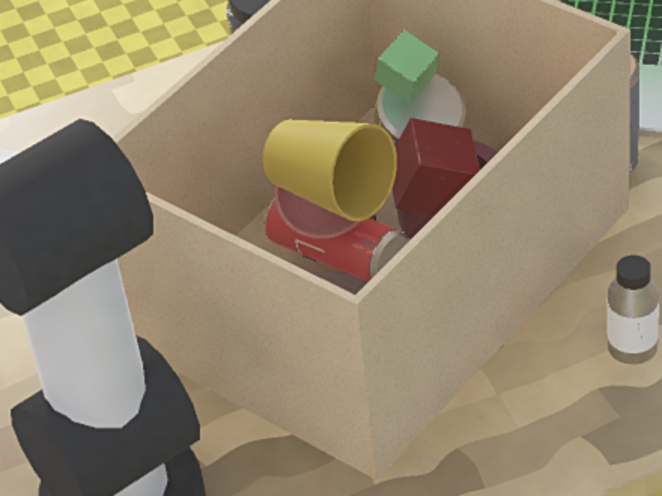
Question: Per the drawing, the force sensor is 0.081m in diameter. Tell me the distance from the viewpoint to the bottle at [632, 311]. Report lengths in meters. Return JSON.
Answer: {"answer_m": 2.03}

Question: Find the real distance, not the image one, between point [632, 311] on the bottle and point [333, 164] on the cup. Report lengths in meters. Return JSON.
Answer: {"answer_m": 0.3}

